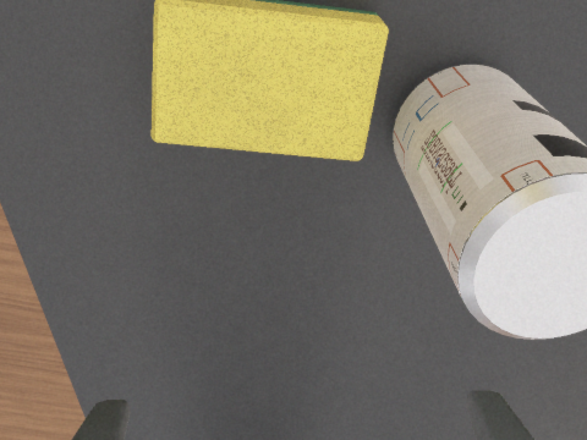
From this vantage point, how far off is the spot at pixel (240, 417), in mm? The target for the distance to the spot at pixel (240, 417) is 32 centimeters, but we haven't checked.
408
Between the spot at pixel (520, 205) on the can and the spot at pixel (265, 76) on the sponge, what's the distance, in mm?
122
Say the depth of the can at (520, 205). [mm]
199
